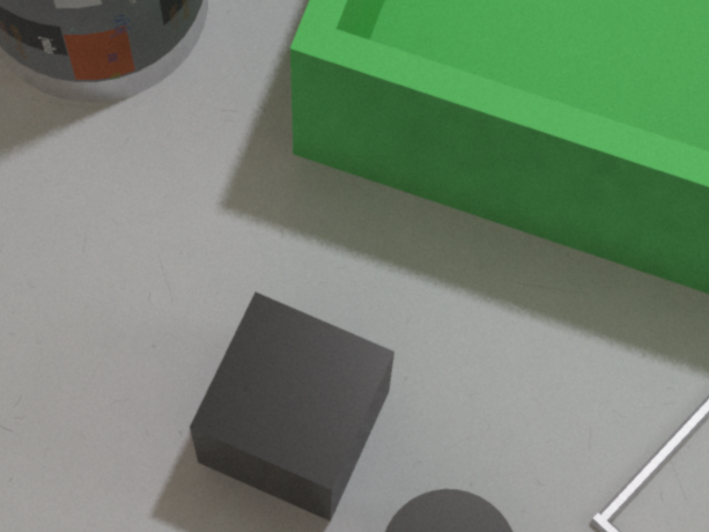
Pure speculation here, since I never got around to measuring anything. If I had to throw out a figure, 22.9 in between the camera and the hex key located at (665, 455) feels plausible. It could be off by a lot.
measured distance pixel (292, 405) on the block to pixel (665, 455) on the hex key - 4.4 in
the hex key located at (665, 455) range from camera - 22.2 in
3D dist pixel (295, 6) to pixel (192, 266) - 3.5 in
